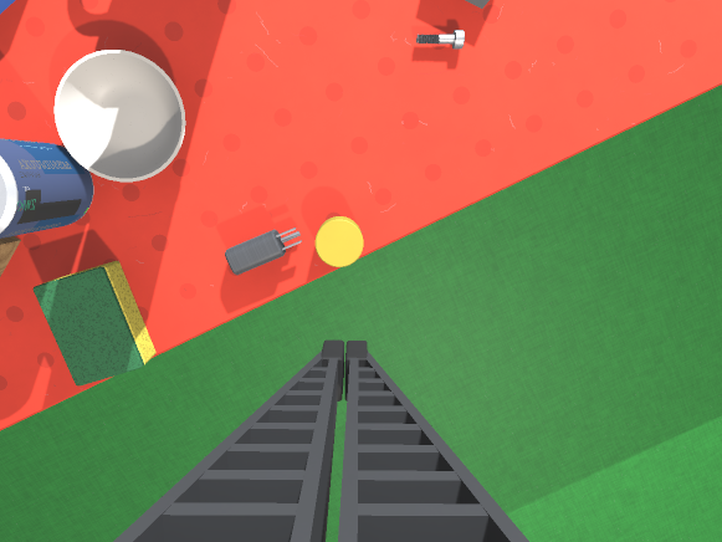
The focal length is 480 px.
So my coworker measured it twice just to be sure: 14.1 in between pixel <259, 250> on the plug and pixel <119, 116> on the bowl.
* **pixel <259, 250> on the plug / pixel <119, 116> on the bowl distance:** 14.1 in
